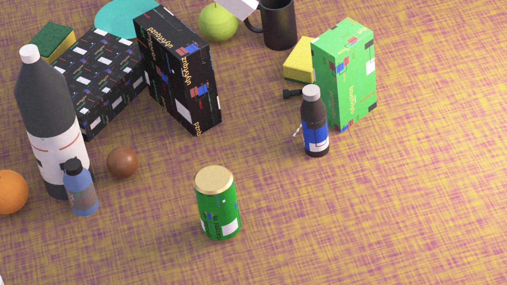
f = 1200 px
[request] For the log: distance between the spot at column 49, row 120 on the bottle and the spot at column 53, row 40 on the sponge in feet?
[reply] Approx. 1.4 feet
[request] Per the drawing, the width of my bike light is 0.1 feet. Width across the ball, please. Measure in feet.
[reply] Approx. 0.2 feet
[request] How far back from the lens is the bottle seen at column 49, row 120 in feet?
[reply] Approx. 6.5 feet
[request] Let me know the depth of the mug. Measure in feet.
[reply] Approx. 7.6 feet
